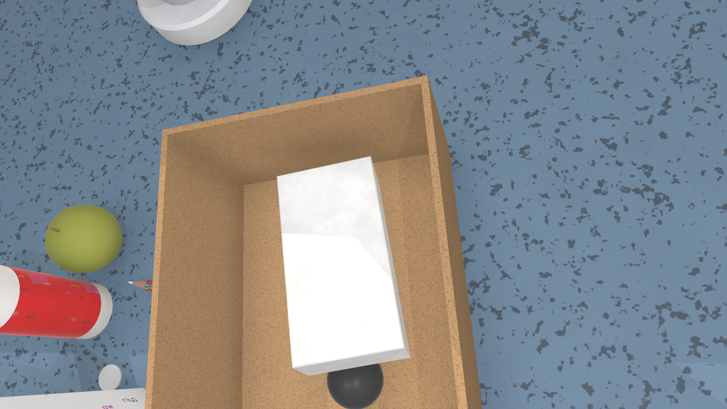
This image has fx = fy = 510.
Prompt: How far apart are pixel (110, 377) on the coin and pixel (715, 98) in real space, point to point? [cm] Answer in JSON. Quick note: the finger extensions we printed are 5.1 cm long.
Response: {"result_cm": 56.3}

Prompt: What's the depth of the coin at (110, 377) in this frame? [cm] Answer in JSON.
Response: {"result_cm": 46.8}

